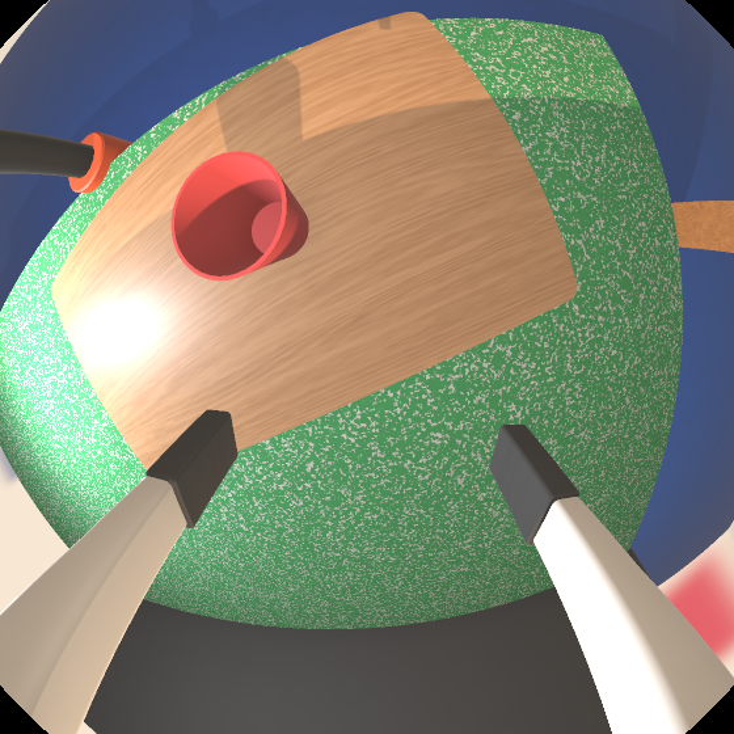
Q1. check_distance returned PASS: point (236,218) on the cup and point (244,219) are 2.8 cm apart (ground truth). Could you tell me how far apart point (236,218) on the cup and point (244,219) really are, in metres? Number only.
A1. 0.028

